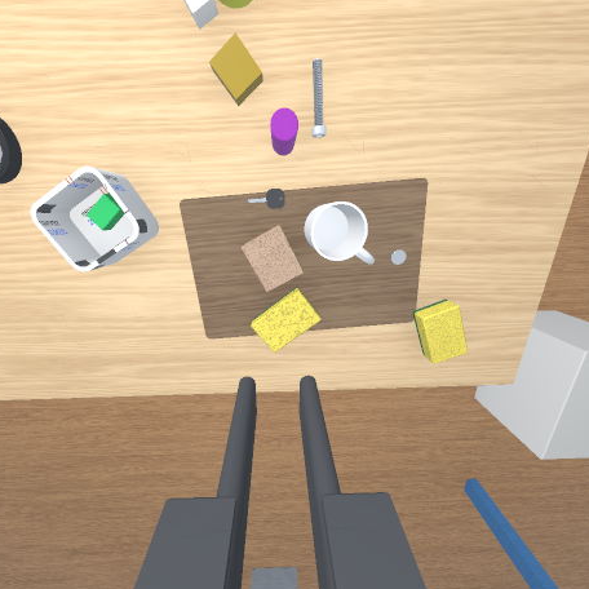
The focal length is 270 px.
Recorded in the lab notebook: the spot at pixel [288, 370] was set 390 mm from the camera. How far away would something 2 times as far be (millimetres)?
780 mm.
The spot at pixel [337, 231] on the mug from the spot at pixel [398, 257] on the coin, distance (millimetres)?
85 mm.
